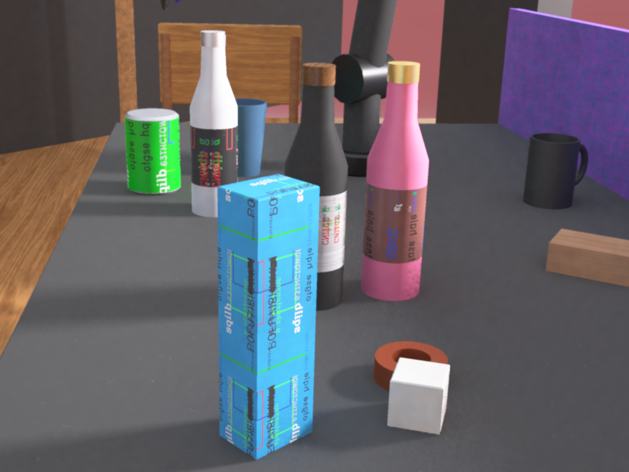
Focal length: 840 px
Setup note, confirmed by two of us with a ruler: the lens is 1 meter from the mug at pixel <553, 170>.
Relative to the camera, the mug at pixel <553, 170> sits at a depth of 1 meter.
